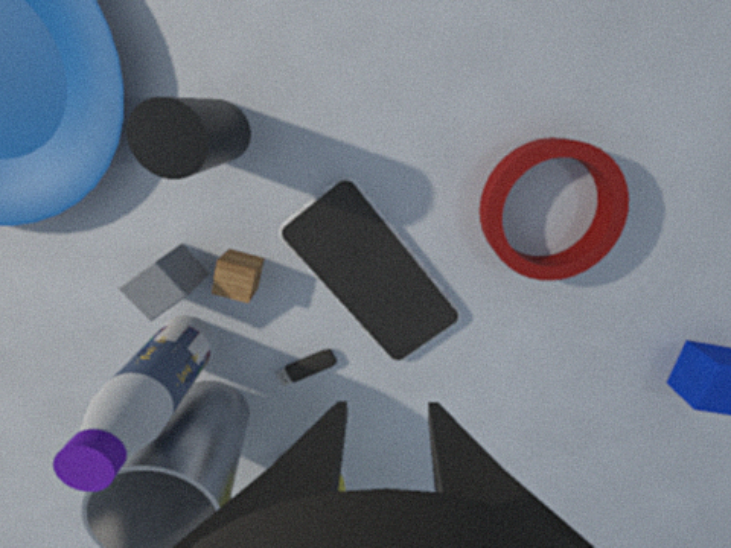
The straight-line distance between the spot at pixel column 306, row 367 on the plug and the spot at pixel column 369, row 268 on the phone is 9.9 centimeters.
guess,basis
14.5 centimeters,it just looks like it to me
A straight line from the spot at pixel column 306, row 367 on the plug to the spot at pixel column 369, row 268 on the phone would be 9.9 centimeters long.
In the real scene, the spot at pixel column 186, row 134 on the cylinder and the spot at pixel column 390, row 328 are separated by 19.6 centimeters, point to point.
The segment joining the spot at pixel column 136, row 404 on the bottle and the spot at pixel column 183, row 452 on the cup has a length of 4.9 centimeters.
